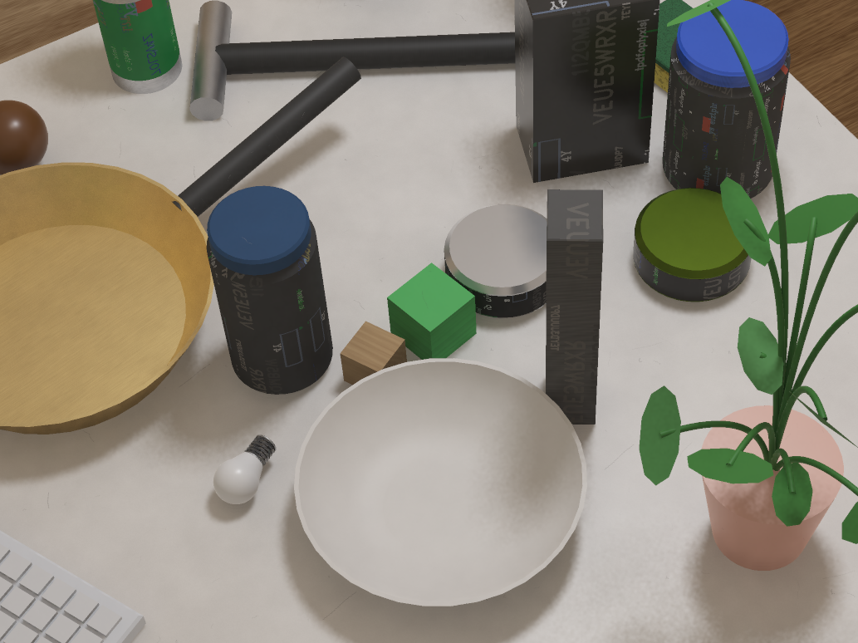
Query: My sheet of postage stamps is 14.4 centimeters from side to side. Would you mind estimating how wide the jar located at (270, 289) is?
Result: Roughly 7.1 centimeters.
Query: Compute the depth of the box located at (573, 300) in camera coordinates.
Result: Estimated at 116.3 centimeters.
